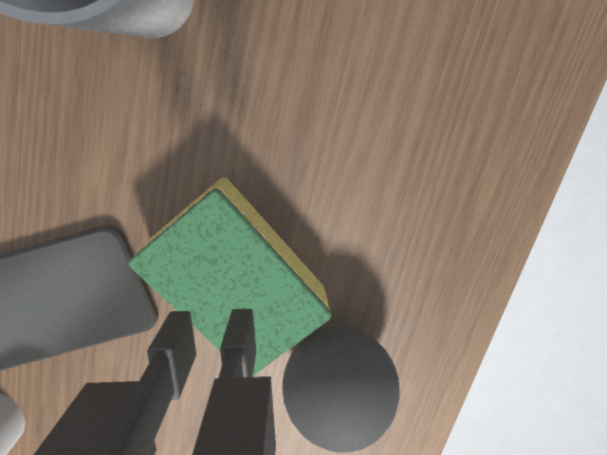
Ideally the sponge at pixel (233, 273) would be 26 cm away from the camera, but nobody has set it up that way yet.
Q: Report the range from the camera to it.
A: roughly 19.8 cm
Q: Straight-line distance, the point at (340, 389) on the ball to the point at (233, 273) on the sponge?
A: roughly 7.8 cm
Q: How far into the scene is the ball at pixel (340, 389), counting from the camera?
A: roughly 19.5 cm
